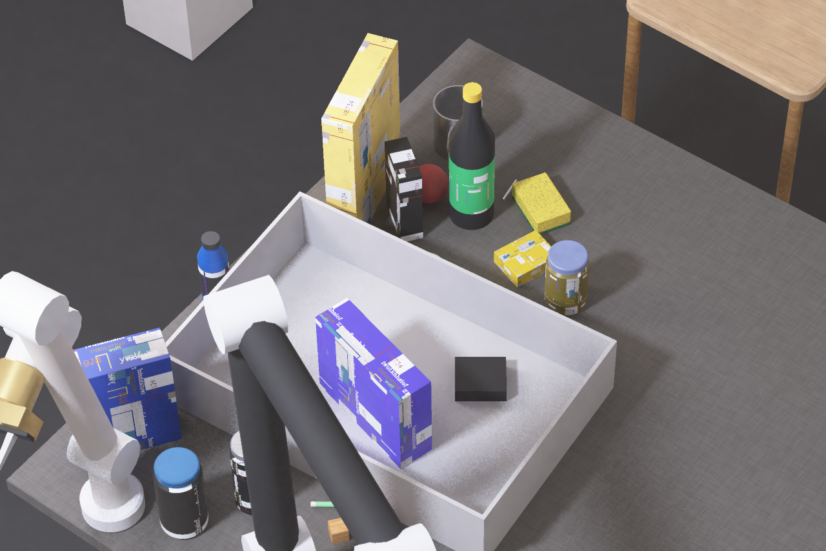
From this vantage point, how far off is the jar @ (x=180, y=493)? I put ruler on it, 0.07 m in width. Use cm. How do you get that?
Physical span: about 7.0 cm (your figure)
Edge pixels: (156, 496), (205, 489)
Span in pixels = sqrt((205 - 156)^2 + (496 - 489)^2) = 49 px
Focal length: about 2530 px
Distance from the camera = focal length * physical span / span in pixels = 2530 * 7.0 / 49 = 361.4 cm
